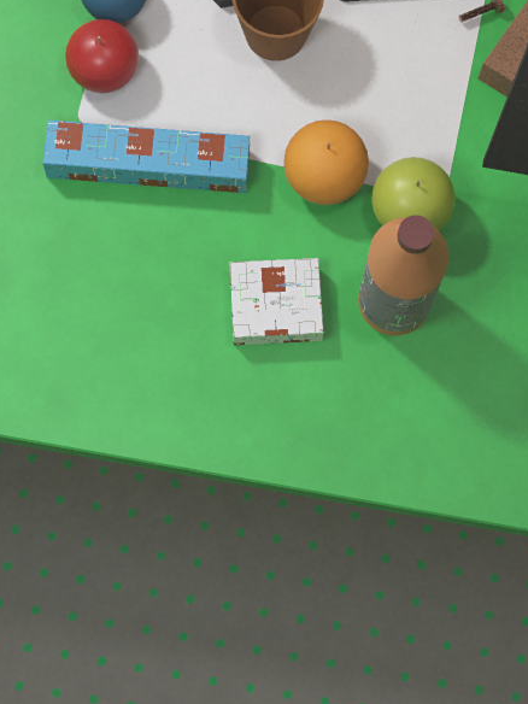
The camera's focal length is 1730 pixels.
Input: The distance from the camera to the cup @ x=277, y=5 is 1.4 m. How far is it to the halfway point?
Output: 0.7 m
